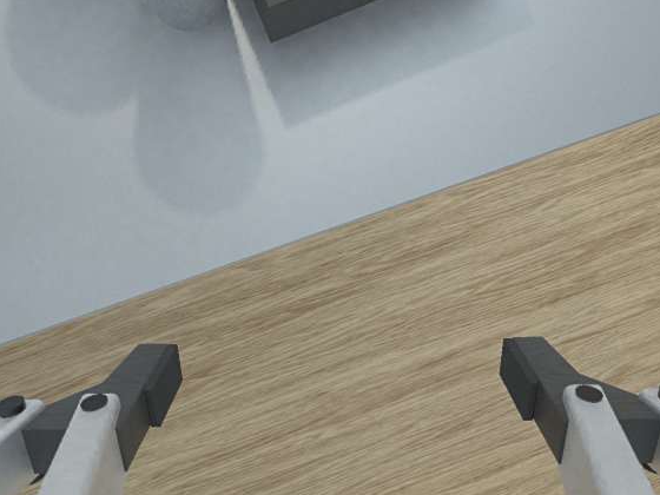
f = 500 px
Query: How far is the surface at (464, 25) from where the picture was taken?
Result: Approx. 332 millimeters.
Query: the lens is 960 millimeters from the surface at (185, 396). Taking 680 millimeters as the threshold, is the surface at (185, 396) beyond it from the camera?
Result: Yes.
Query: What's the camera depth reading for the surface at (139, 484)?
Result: Approx. 968 millimeters.
